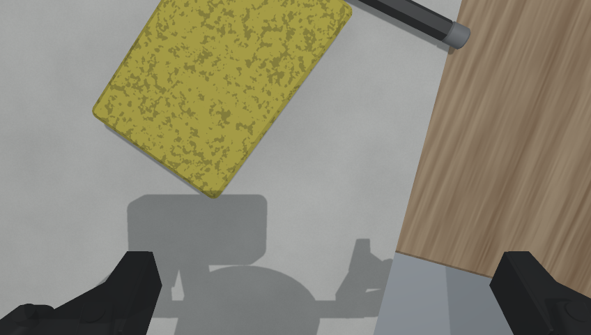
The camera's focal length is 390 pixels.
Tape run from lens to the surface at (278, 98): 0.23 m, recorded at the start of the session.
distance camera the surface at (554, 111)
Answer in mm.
265 millimeters from the camera.
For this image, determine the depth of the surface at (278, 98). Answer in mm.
The camera is 230 millimeters from the surface at (278, 98).
